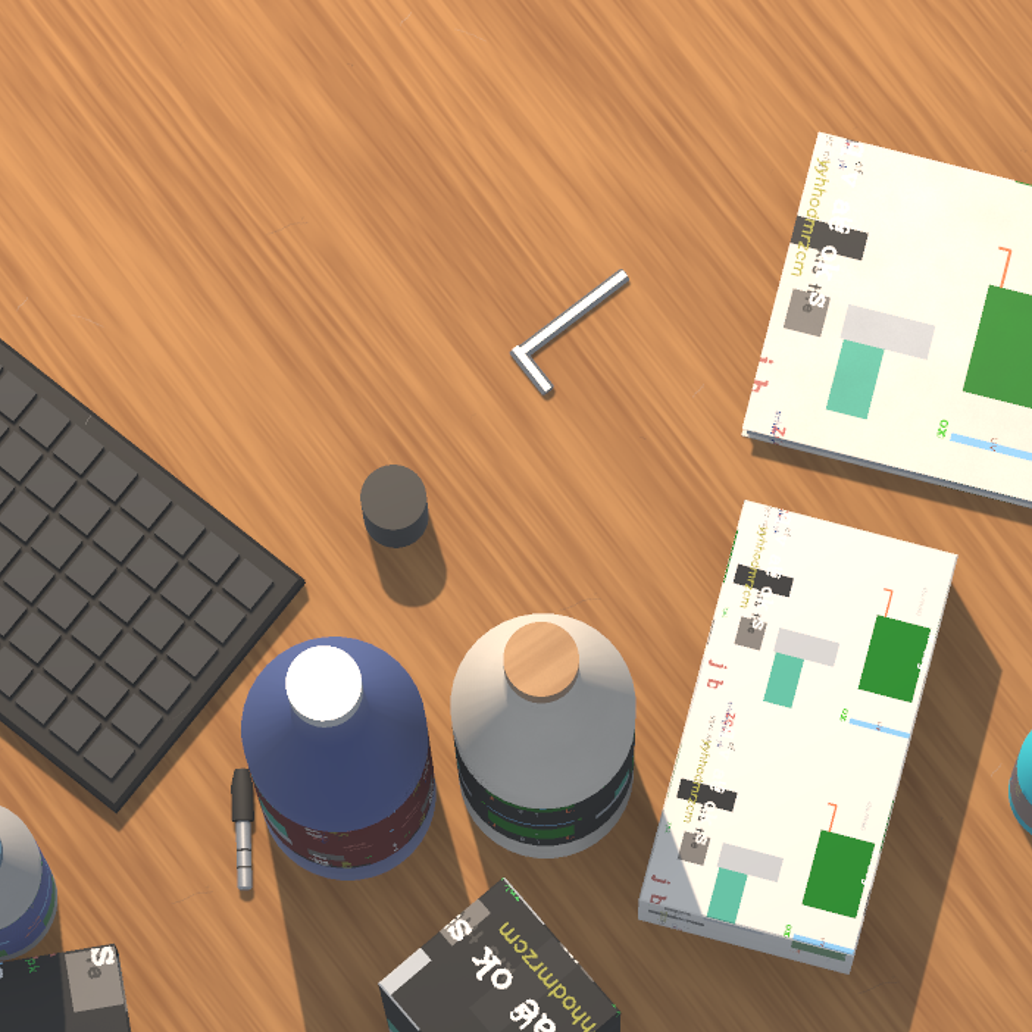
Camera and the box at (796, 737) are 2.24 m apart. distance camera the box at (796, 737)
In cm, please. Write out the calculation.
Depth = 224.0 cm (given)
No estimate is needed, so the answer is 224.0 cm.
